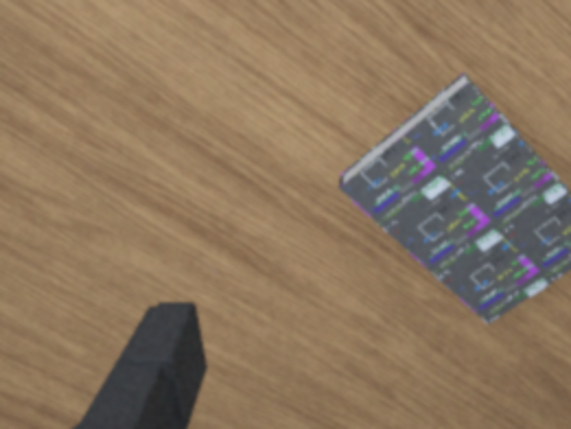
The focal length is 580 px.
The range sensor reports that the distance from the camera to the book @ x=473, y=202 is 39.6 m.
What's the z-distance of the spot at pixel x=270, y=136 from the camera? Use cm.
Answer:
41.5 centimetres
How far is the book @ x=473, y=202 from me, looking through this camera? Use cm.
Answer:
It looks closer to 39.6 centimetres, so I'd double-check that 39.6 m.
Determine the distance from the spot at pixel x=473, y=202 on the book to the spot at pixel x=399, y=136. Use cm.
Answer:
7.2 centimetres
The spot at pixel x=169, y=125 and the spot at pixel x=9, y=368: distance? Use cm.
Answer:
28.8 centimetres
